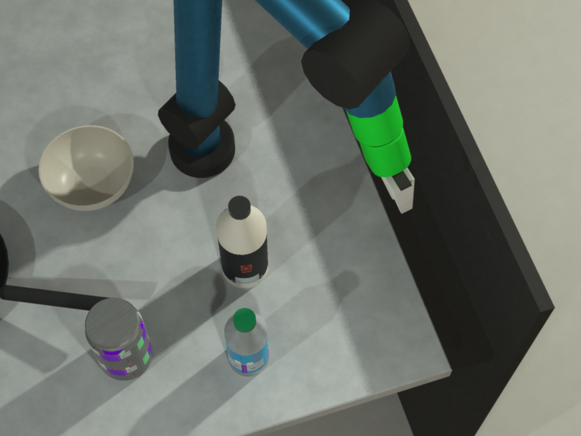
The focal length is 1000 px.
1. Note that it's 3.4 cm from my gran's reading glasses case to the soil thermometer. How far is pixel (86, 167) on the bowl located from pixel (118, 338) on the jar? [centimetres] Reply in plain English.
The distance from pixel (86, 167) on the bowl to pixel (118, 338) on the jar is 37.1 cm.
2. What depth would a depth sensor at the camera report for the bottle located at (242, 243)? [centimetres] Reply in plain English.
Relative to the camera, the bottle located at (242, 243) sits at a depth of 136.5 cm.
